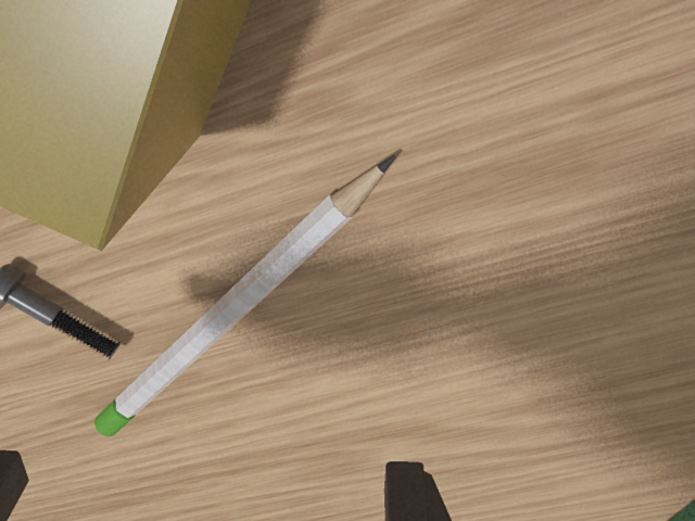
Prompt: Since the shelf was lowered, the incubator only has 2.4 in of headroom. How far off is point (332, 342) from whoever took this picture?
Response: ~7 in.

